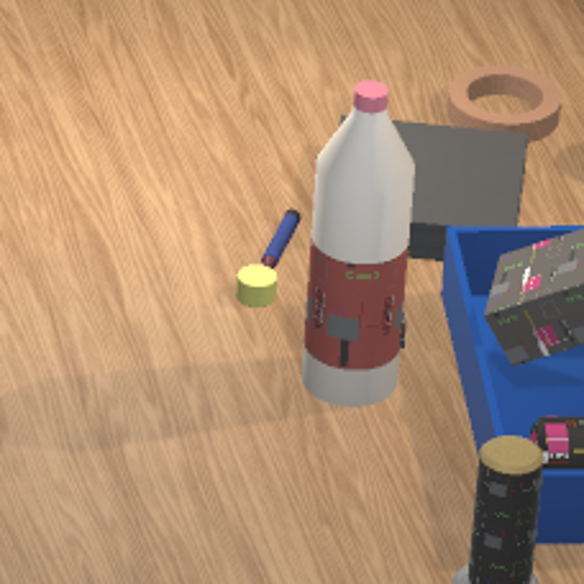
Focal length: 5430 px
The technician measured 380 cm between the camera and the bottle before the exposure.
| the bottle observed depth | 380 cm |
